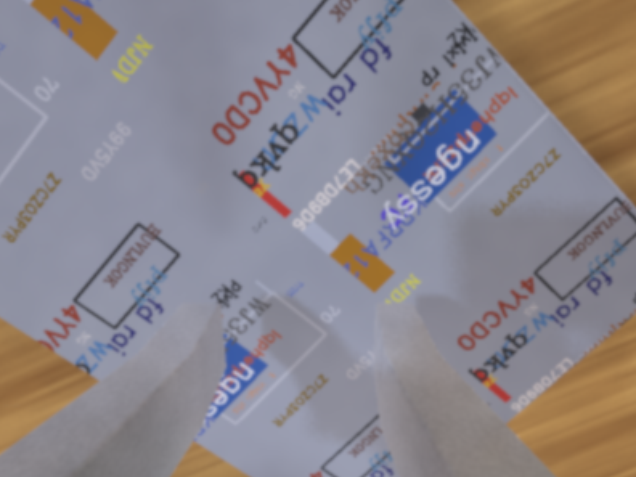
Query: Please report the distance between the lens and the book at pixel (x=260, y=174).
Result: 12.4 cm.
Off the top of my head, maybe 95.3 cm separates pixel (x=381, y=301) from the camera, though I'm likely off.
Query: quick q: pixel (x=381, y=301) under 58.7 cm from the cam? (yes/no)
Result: Yes.
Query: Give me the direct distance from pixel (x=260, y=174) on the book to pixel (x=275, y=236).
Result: 1.9 cm.
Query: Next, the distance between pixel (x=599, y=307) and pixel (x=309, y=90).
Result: 11.6 cm.
